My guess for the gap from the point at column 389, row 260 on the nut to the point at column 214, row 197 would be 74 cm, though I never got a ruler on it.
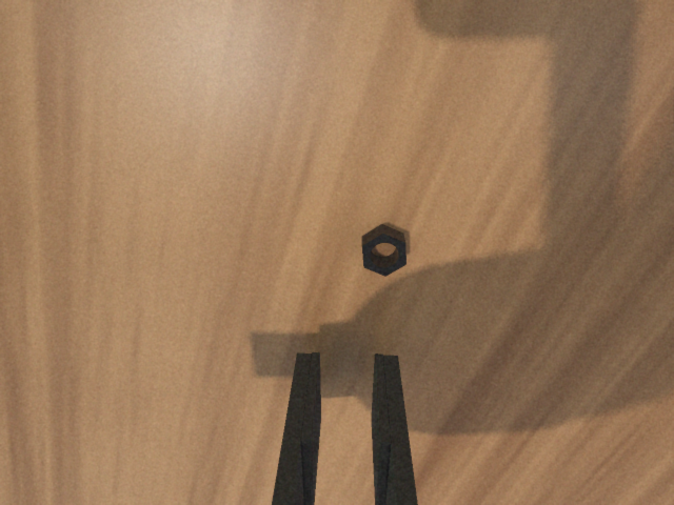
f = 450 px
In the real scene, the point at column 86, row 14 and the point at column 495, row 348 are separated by 12 cm, point to point.
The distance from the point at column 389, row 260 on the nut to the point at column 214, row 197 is 4 cm.
